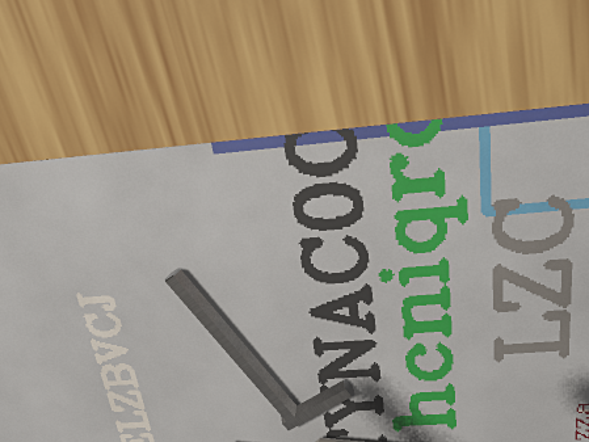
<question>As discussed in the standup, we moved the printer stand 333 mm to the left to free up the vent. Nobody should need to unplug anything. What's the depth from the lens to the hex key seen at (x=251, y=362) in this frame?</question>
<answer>247 mm</answer>
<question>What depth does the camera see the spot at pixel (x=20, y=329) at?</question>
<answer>263 mm</answer>
